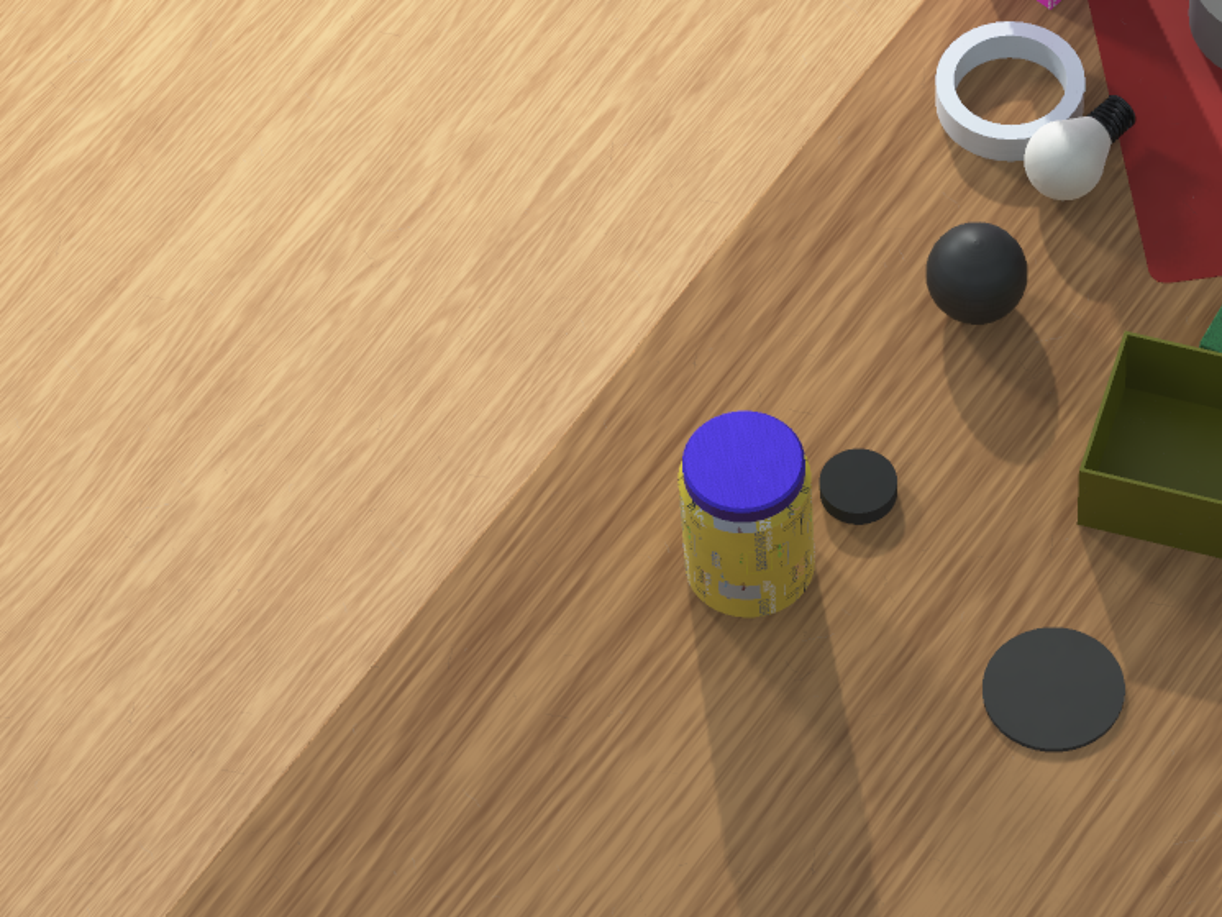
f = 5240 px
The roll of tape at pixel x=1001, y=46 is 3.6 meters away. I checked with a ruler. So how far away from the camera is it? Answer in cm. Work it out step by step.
Depth ≈ 360.0 cm (from the question)
No estimate is needed, so the answer is 360.0 cm.
